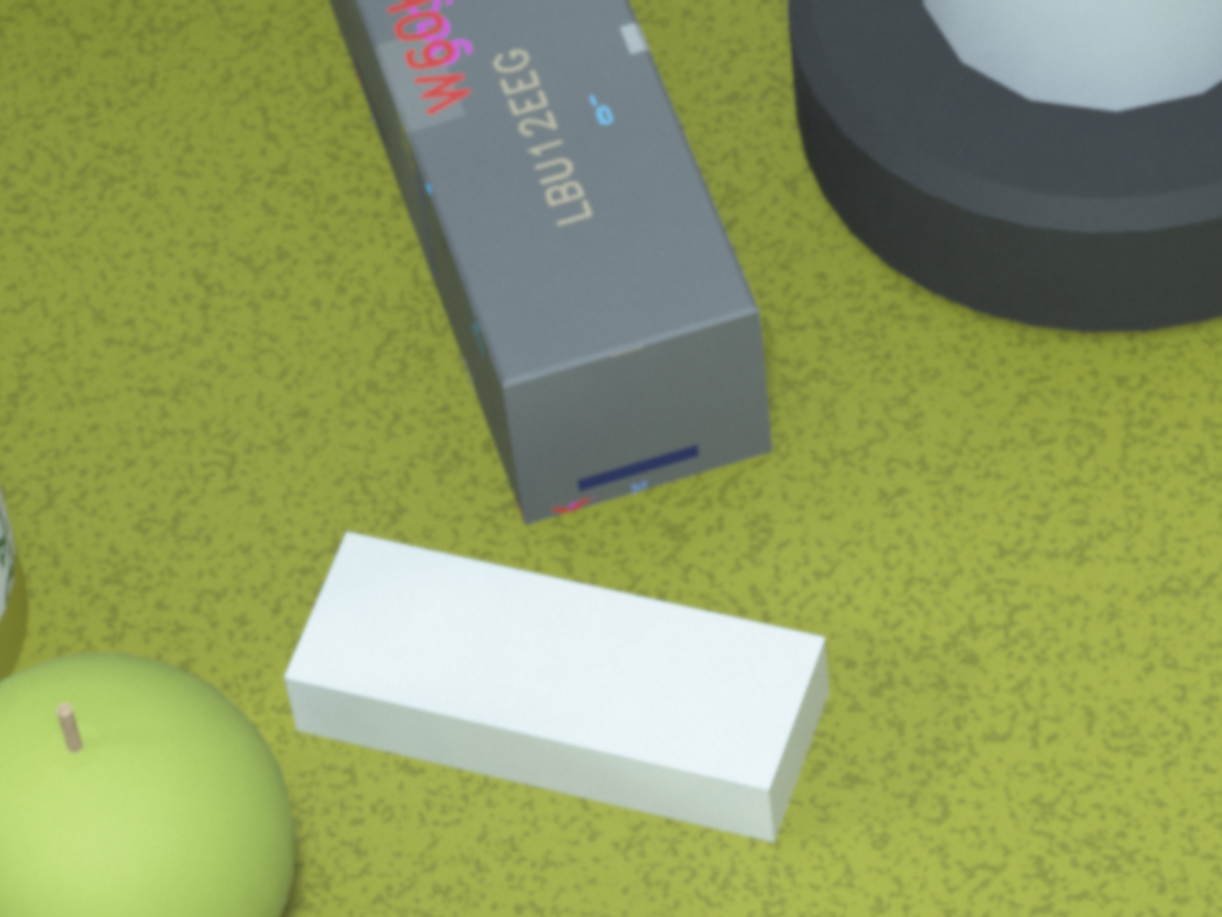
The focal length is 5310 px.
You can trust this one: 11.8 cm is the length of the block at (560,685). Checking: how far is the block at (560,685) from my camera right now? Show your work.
Actual size = 11.8 cm (as stated)
Edges: (308, 624), (808, 742)
Size in pixels = √((808 - 308)² + (742 - 624)²) = 514 px
Distance = focal length × actual size / size in pixels = 5310 × 11.8 / 514 = 121.9 cm
